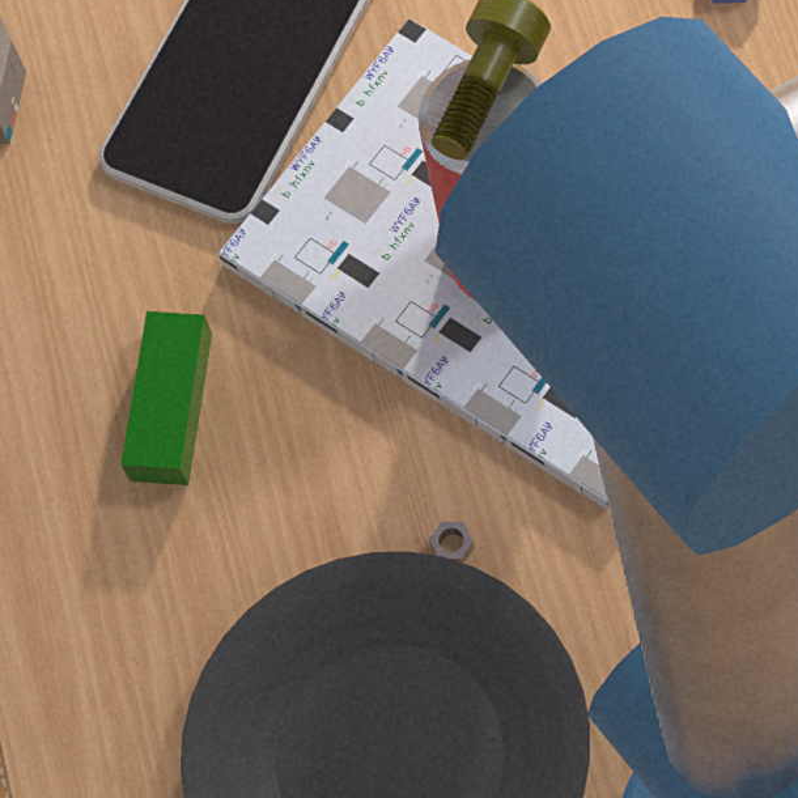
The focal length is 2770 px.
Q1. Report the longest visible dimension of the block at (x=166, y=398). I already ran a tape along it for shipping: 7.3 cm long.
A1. 7.3 cm.

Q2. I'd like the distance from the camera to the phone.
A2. The camera is 124.3 cm from the phone.

